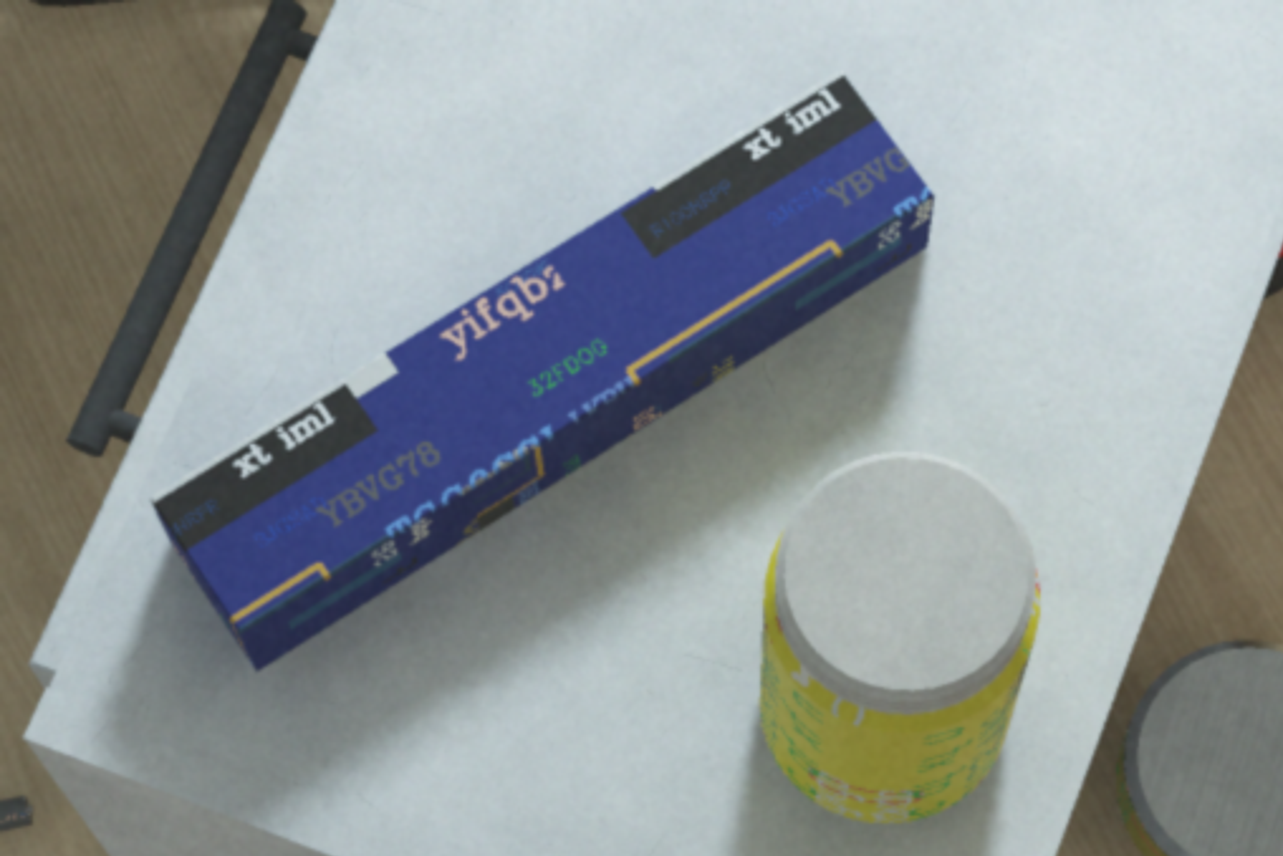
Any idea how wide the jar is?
2.4 inches
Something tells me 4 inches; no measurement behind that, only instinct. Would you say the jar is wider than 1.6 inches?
yes
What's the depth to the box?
35.5 inches
